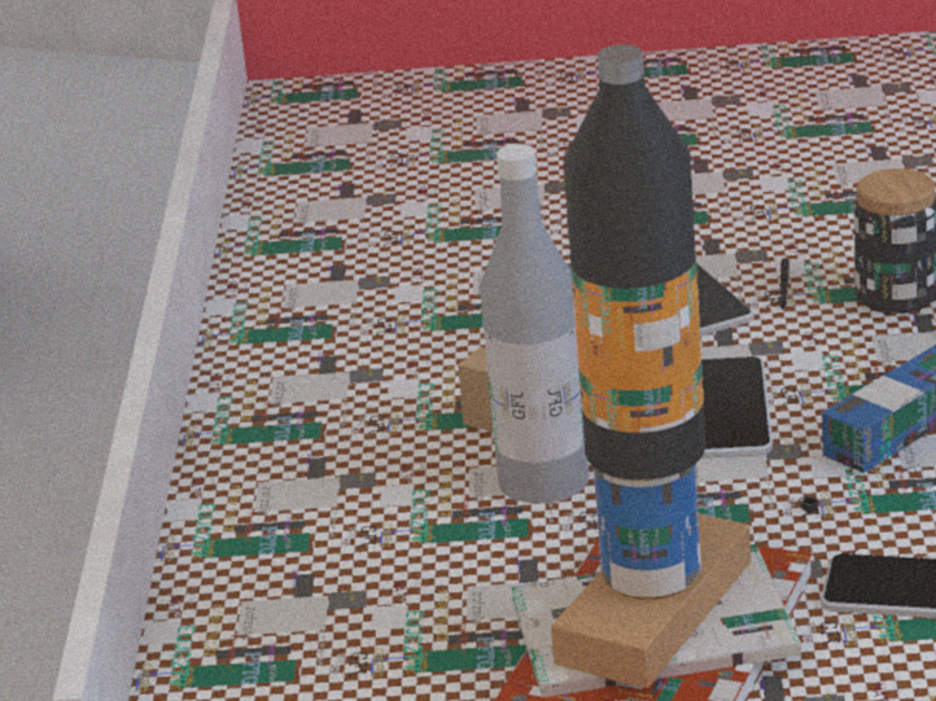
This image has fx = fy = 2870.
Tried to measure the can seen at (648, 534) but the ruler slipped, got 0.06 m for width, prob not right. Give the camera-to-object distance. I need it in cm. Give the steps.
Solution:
Physical size ≈ 7.2 cm
Endpoints: (599, 535), (698, 529)
Size in the image = sqrt((698 - 599)^2 + (535 - 529)^2) = 99 px
Depth = focal length * physical size / size in the image = 2870 * 7.2 / 99 = 208.7 cm
